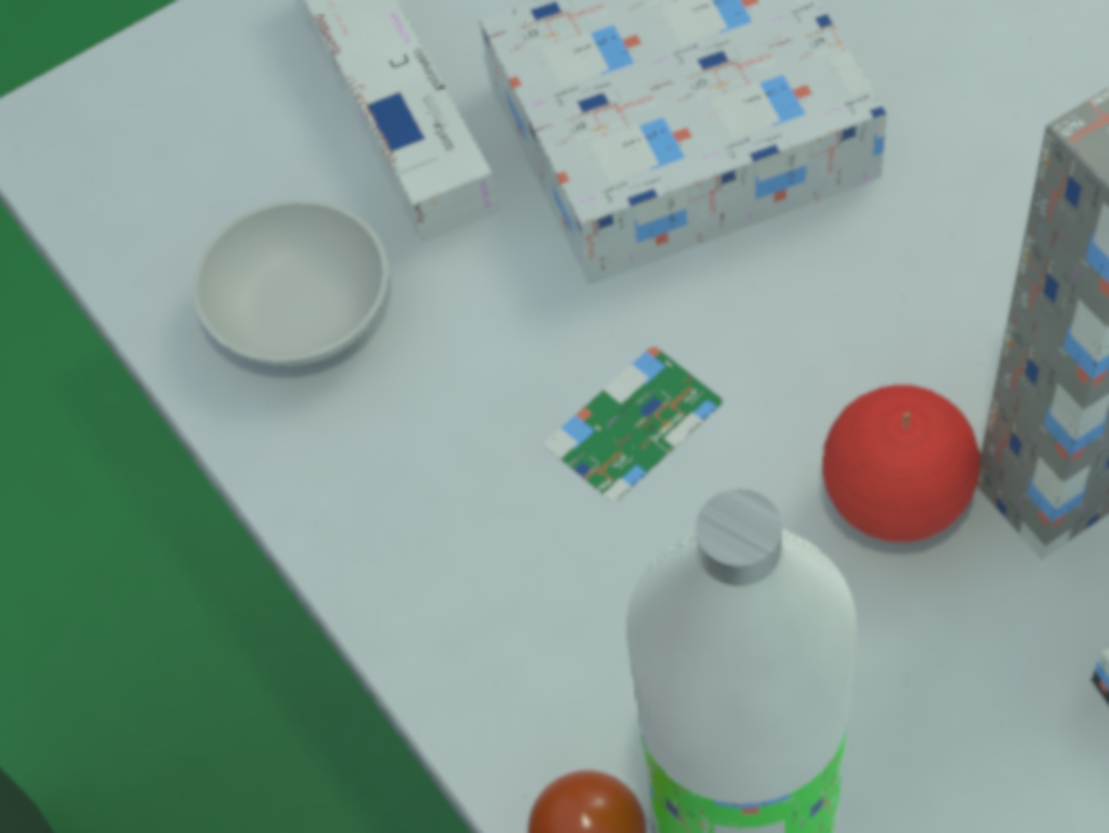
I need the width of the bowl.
About 104 mm
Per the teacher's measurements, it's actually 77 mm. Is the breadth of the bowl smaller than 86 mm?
Yes
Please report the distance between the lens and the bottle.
About 534 mm
